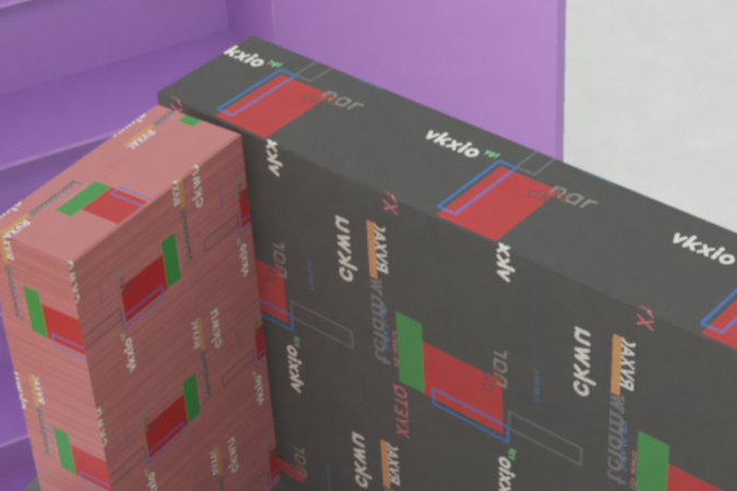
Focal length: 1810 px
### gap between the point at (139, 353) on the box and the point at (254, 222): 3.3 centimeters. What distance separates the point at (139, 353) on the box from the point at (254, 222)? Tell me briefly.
I get 3.3 centimeters.

